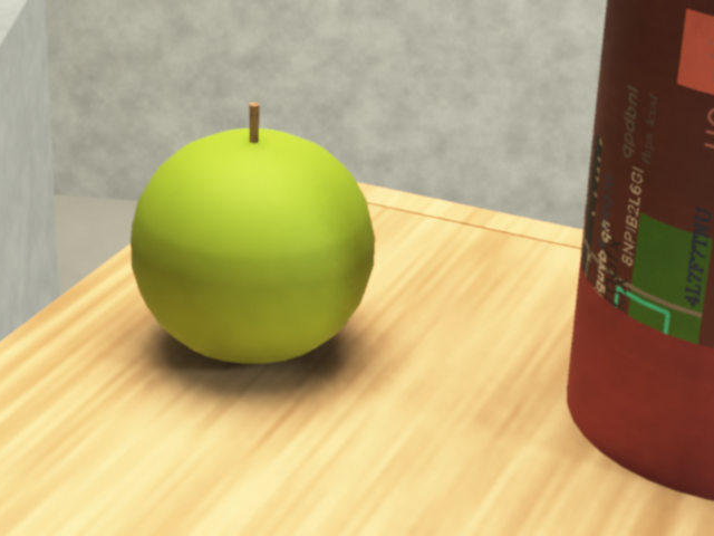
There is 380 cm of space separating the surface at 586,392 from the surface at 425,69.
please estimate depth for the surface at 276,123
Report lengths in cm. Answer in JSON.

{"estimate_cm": 441.8}

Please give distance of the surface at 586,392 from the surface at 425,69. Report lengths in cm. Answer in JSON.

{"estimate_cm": 380}

